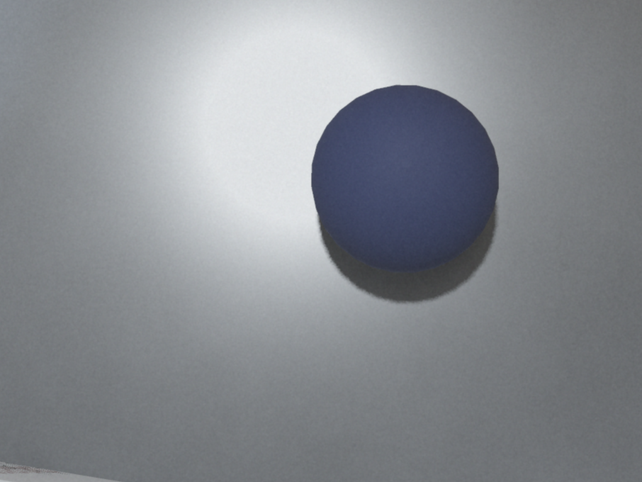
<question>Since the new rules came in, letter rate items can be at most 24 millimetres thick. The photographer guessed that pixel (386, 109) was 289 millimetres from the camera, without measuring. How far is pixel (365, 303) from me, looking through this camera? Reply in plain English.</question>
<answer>The depth of pixel (365, 303) is 386 millimetres.</answer>
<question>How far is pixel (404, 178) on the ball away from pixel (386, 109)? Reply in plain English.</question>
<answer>Going straight from pixel (404, 178) on the ball to pixel (386, 109) covers 16 millimetres.</answer>
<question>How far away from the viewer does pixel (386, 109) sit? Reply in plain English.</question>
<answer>The camera sees pixel (386, 109) at a depth of 356 millimetres.</answer>
